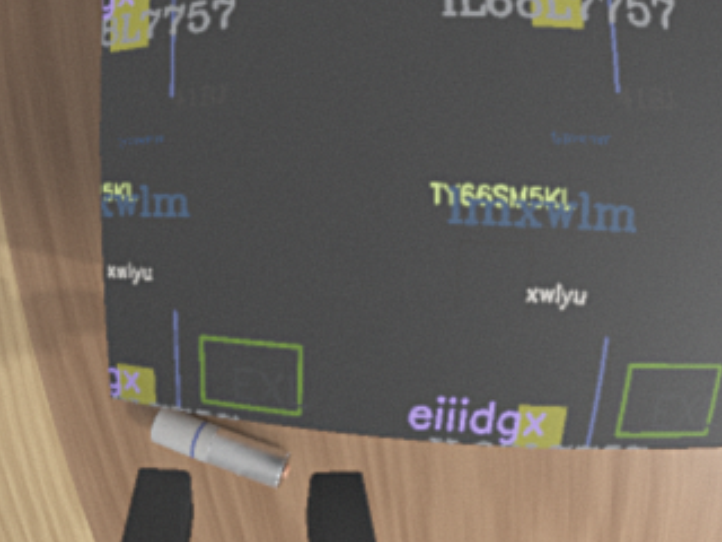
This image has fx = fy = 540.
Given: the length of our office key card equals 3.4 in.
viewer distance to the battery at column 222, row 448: 7 in
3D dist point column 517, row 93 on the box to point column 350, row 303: 1.5 in
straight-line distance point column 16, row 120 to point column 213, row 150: 6.5 in
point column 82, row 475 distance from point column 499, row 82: 9 in
